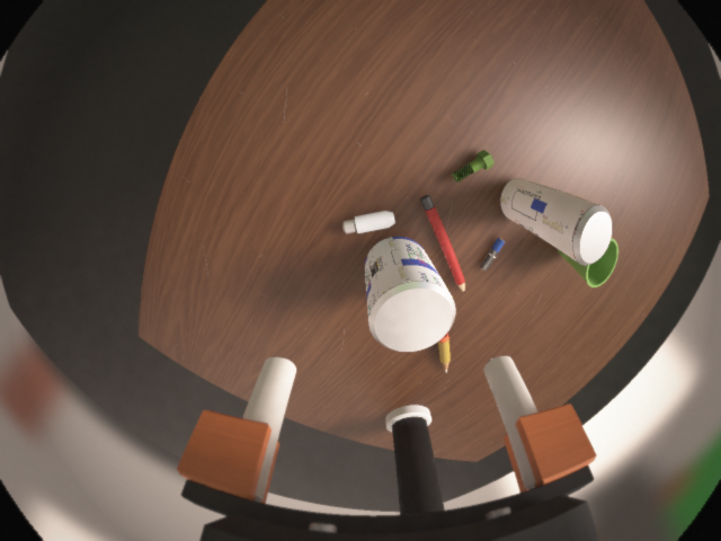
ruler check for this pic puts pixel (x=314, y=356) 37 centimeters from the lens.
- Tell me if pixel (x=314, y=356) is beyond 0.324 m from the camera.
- yes
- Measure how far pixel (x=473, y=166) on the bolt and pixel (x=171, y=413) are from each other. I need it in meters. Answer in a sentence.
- It comes to 2.923 m.
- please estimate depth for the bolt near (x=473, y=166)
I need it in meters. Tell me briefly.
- 0.237 m.
